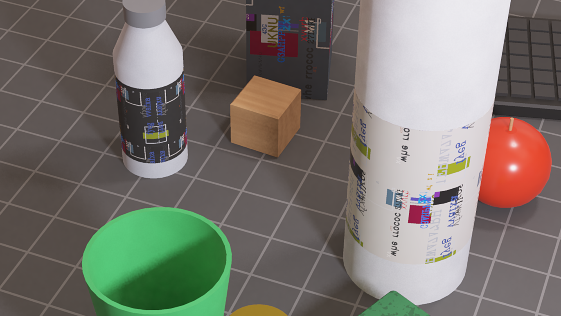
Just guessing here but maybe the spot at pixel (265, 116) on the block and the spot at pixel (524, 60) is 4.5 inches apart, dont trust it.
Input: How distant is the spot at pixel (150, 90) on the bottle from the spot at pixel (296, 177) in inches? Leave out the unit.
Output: 5.4
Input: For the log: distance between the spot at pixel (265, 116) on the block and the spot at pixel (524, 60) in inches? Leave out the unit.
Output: 9.6
